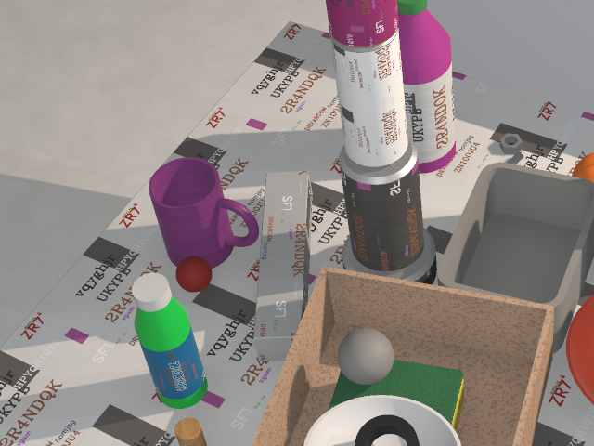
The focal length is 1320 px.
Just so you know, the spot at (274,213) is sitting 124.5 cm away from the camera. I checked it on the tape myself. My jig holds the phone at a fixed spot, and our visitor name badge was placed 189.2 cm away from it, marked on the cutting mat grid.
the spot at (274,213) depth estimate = 124.5 cm.
